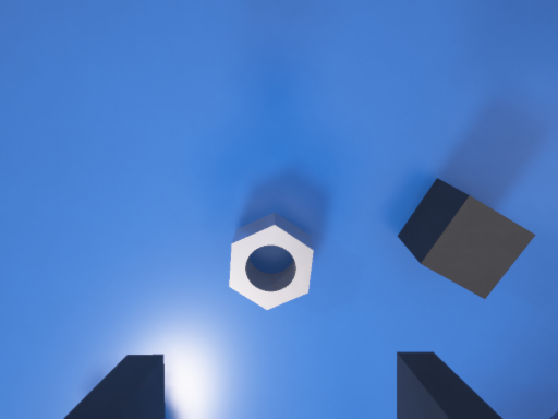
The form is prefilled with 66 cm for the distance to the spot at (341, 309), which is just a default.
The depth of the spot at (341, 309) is 22.2 cm.
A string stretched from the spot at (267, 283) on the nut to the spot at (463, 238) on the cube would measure 9.4 cm.
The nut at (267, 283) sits 20.4 cm from the camera.
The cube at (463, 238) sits 17.2 cm from the camera.
